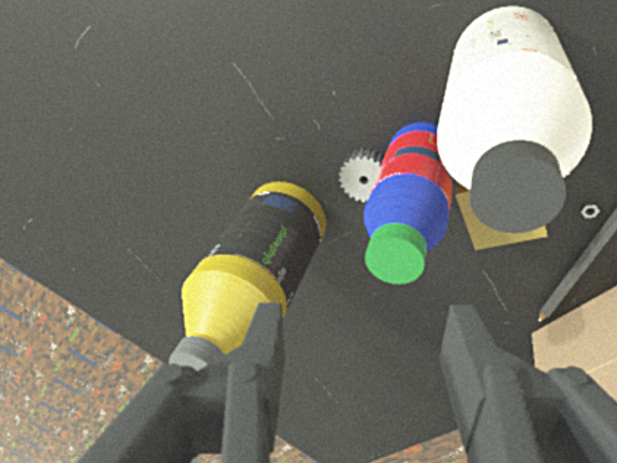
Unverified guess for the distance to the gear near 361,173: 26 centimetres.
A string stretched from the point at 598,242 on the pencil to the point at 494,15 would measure 17.5 centimetres.
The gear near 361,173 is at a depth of 32.8 centimetres.
